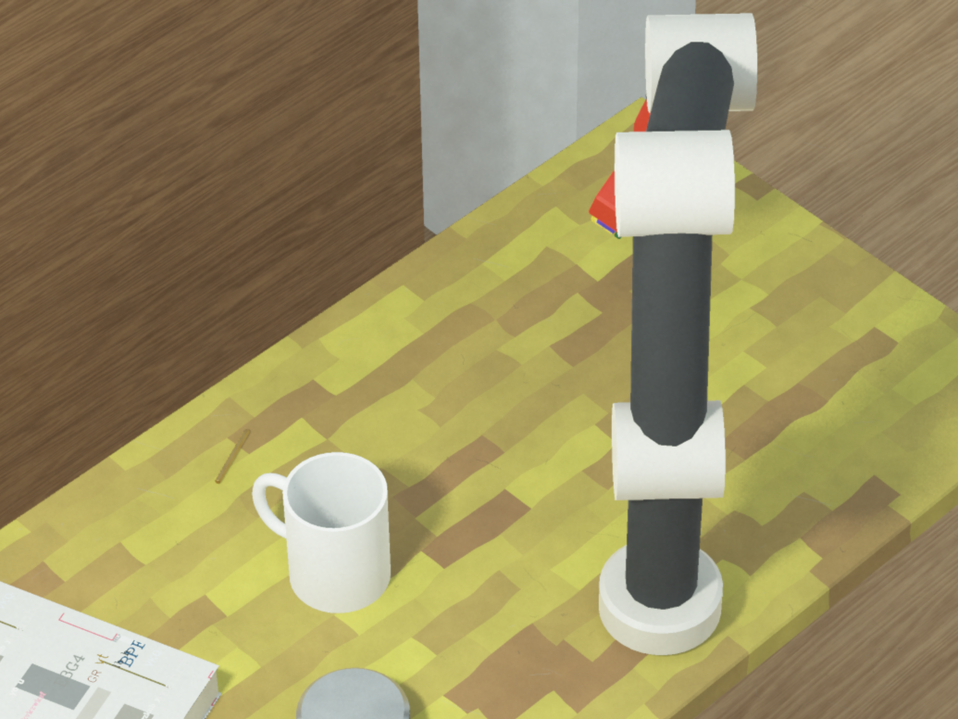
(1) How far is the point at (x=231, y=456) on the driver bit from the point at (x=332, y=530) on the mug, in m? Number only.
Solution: 0.2
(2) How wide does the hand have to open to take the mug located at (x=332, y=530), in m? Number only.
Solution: 0.08
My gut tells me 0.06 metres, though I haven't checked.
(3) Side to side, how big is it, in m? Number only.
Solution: 0.08
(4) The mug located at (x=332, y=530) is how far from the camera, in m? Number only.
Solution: 2.55
